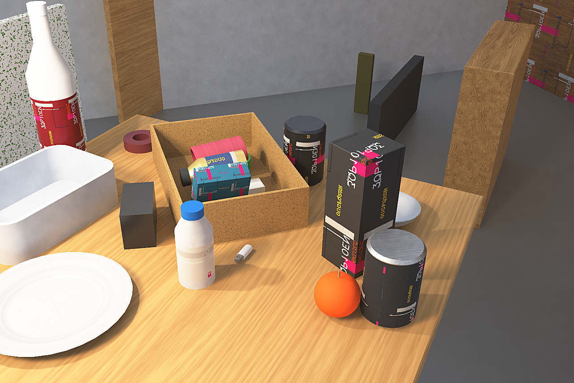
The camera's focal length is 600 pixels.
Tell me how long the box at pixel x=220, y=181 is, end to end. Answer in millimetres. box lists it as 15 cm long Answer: 150
